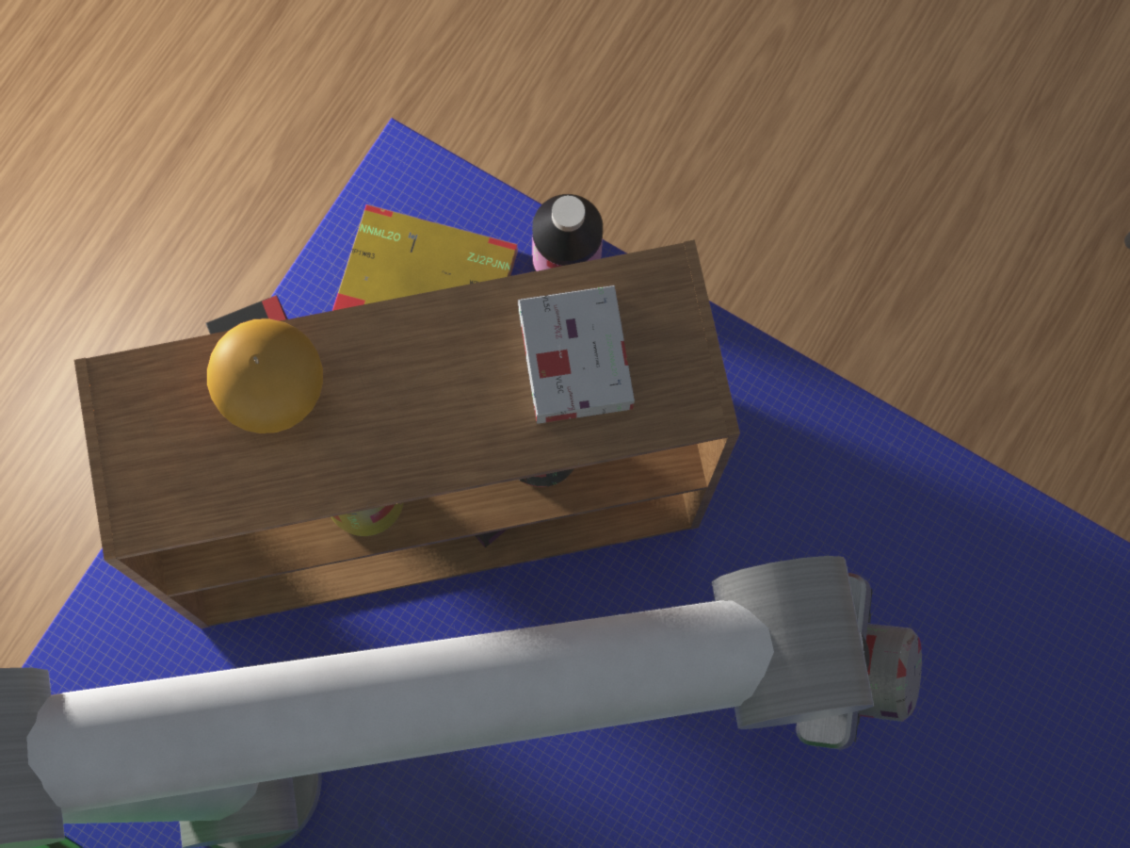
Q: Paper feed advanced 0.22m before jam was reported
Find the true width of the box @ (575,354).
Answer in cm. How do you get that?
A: Distance from the camera ≈ 138.5 cm
Edge pixels: (528, 362), (624, 346)
Span in the image = sqrt((624 - 528)^2 + (362 - 346)^2) = 97 px
Focal length ≈ 1860 px
True span = distance from the camera * span in the image / focal length = 138.5 * 97 / 1860 = 7.2 cm
